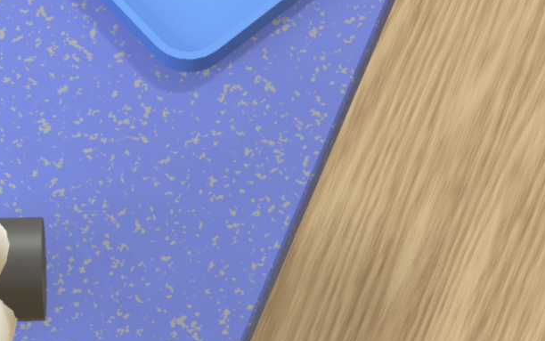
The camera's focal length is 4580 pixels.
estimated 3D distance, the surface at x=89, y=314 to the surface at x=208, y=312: 0.08 meters
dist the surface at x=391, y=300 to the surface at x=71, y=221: 0.88 meters
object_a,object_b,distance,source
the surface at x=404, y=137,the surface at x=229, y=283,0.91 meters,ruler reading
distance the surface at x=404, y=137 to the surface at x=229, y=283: 0.91 meters
